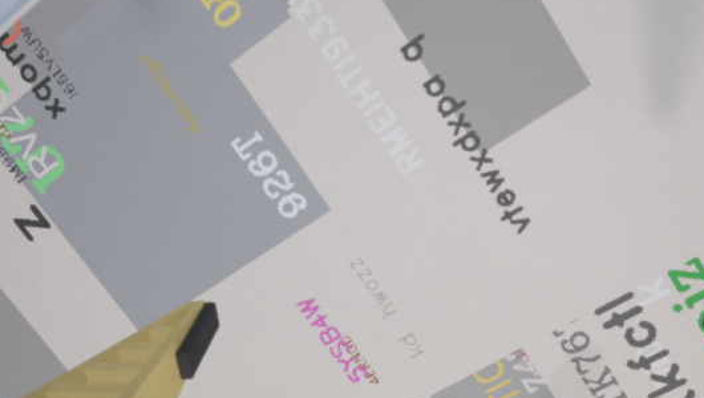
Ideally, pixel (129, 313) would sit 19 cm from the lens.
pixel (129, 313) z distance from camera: 16 cm
